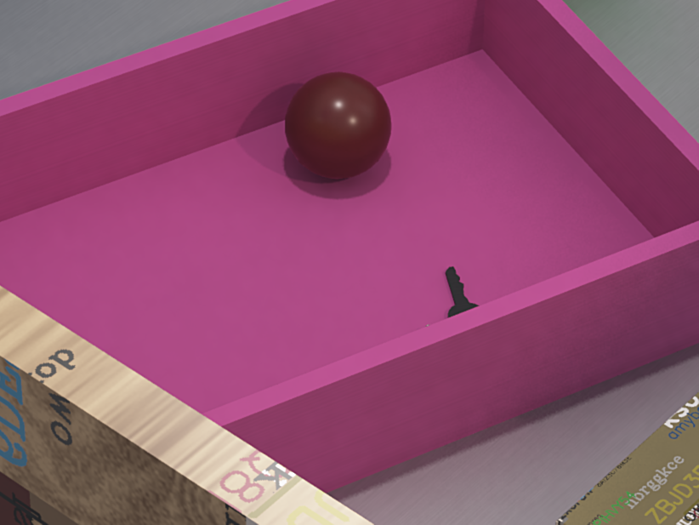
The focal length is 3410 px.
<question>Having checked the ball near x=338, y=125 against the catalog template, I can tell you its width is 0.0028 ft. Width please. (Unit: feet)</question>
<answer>About 0.2 ft, going by the photo. Is 0.0028 ft a typo?</answer>
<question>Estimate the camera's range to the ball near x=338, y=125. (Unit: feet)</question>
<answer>5.8 ft</answer>
